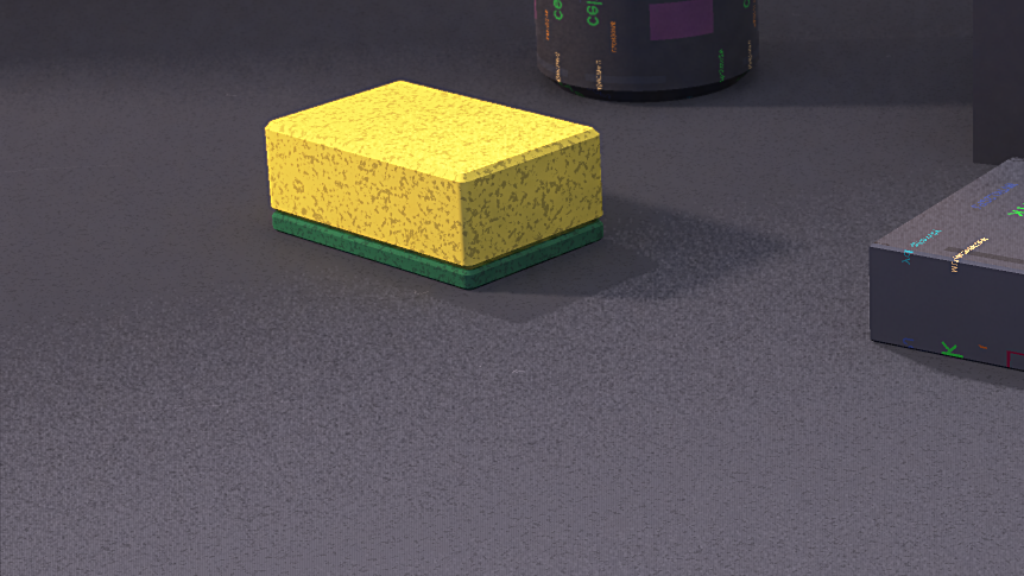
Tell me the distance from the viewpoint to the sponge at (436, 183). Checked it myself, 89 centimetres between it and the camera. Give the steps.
Depth = 89.0 cm (as stated)
So the depth is 89.0 cm.
